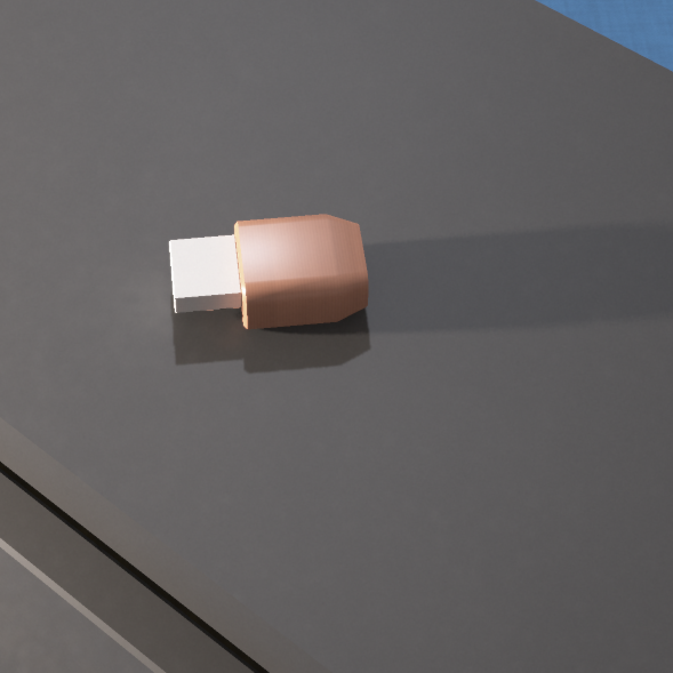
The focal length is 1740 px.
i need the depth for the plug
About 32 cm

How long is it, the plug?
About 4 cm

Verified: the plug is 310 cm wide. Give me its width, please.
It looks closer to 2 cm, so I'd double-check that 310 cm.

